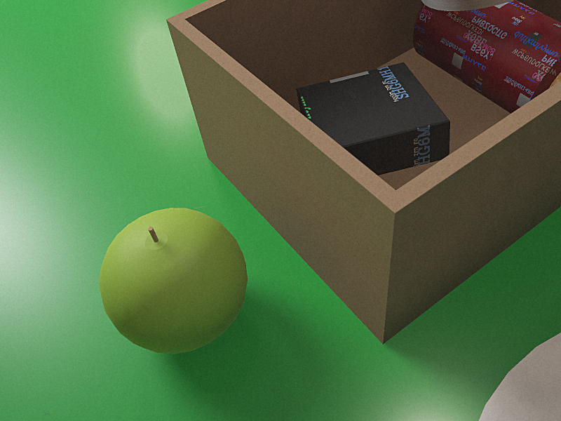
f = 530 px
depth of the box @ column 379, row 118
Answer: 31.8 cm
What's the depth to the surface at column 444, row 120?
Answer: 30.4 cm
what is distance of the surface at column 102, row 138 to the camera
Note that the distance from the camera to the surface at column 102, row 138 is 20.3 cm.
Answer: 20.3 cm
